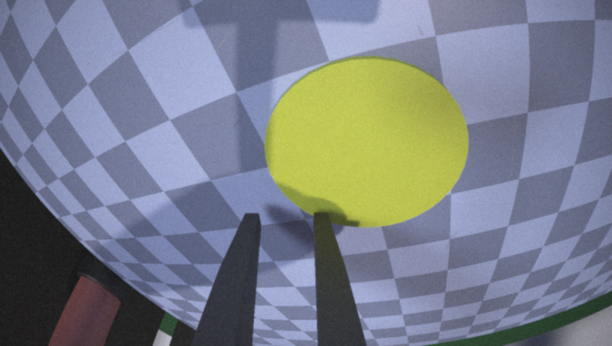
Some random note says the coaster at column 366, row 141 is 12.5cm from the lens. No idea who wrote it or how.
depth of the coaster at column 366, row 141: 11.1cm.
